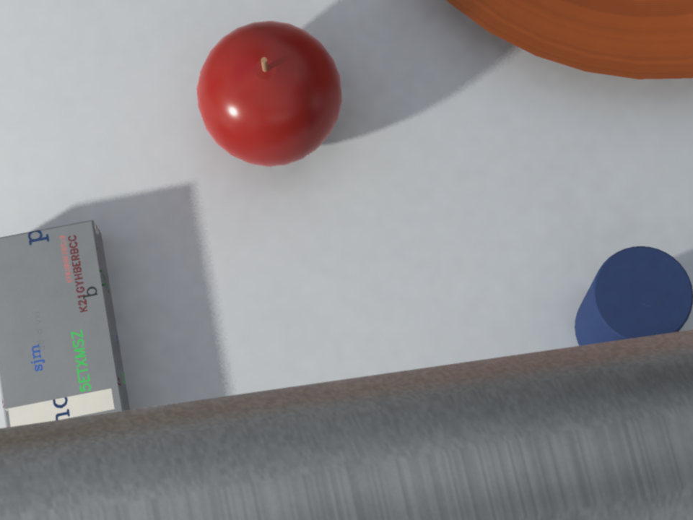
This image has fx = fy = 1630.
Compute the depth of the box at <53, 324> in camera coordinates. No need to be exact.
About 27 in
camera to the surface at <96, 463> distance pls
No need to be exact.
About 13 in
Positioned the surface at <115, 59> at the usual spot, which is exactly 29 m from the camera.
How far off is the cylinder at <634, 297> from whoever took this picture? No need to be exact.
About 26 in
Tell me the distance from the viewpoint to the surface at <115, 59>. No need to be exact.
About 29 in, going by the photo. Is 29 m a typo?
